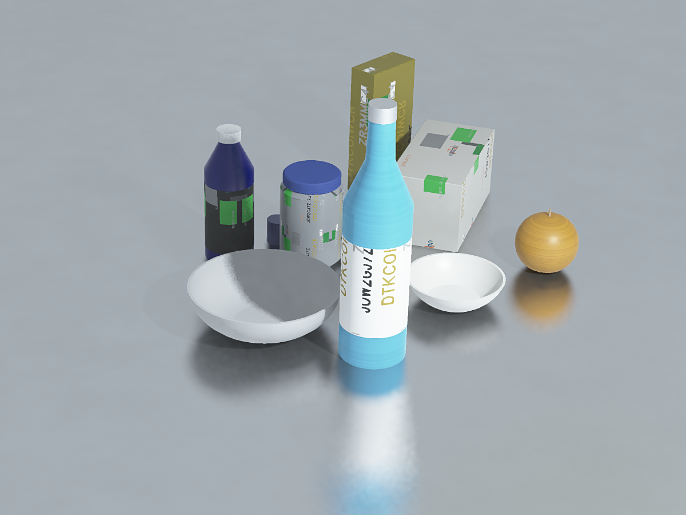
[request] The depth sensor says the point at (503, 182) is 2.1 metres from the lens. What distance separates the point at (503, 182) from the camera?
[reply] 2.1 metres
